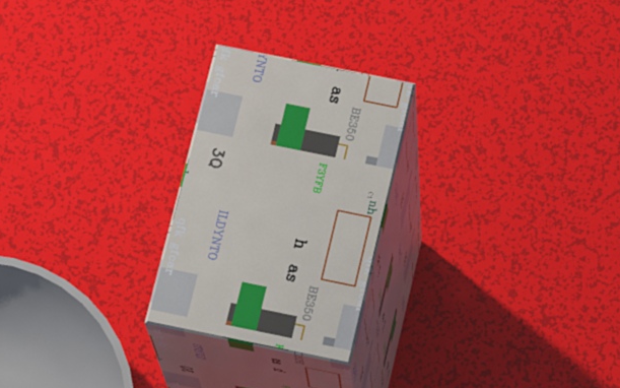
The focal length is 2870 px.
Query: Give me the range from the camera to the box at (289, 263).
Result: 910 millimetres
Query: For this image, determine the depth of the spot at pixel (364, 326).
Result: 921 millimetres
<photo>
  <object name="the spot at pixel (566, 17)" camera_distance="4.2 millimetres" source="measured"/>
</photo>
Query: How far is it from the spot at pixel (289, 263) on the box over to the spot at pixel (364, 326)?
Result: 34 millimetres
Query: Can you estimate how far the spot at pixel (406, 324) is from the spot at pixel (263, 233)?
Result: 167 millimetres
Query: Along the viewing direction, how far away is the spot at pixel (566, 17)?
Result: Roughly 1106 millimetres. The 4.2 millimetres figure must have the wrong number or unit.
